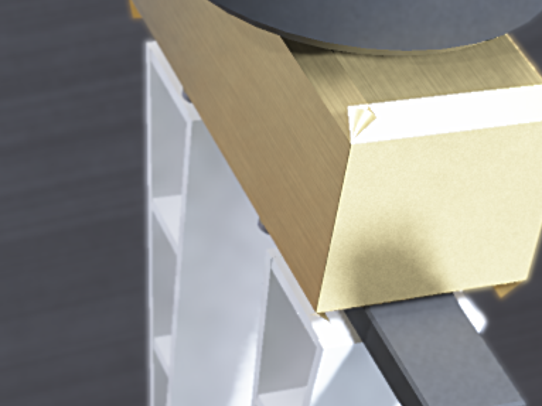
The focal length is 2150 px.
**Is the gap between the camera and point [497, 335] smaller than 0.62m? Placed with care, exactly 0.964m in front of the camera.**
Nope

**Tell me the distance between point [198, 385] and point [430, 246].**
I get 0.099m.

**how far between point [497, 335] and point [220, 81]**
It comes to 0.651m.

